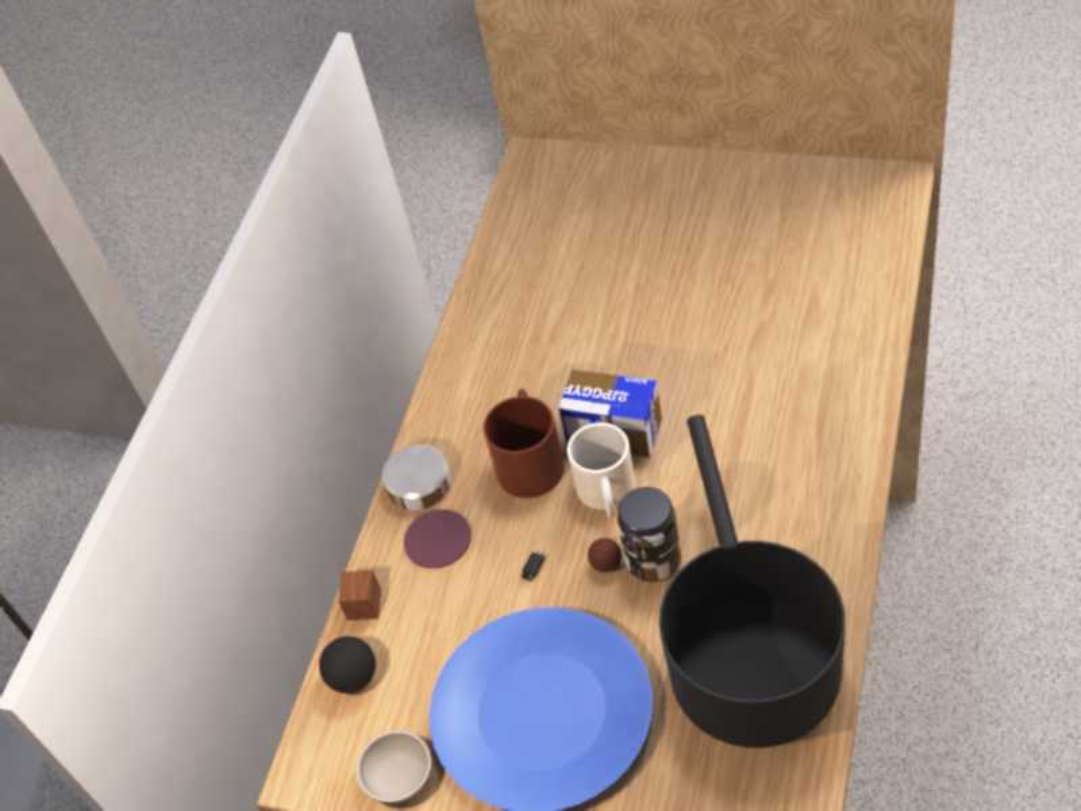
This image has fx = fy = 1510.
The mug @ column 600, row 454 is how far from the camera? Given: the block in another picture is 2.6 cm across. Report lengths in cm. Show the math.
Actual size ≈ 7.1 cm
Opposite edges: (574, 476), (631, 464)
Apparent size = √((631 − 574)² + (476 − 464)²) = 58 px
Depth = focal length × actual size / apparent size = 1510 × 7.1 / 58 = 184.8 cm
